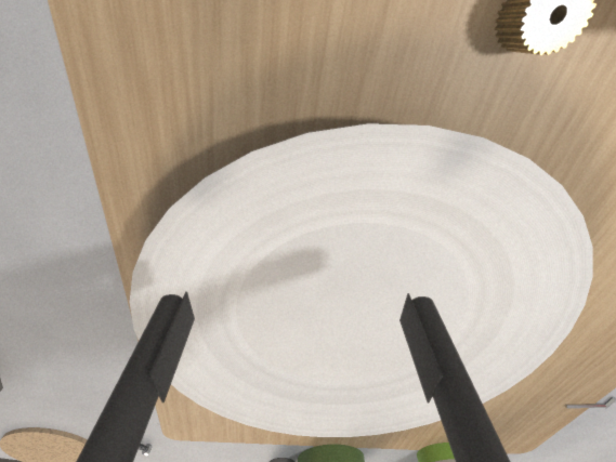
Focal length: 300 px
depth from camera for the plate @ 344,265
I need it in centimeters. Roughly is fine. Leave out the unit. 17
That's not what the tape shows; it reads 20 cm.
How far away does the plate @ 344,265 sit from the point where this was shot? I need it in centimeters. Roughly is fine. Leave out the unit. 20
